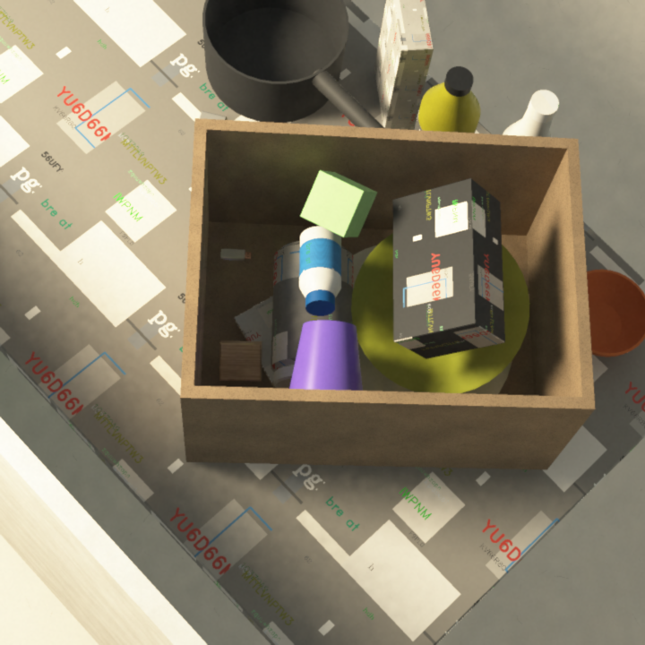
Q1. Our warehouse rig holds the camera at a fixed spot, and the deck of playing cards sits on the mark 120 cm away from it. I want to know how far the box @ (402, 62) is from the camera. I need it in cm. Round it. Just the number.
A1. 155

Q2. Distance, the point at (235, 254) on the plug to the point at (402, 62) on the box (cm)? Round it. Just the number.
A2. 29

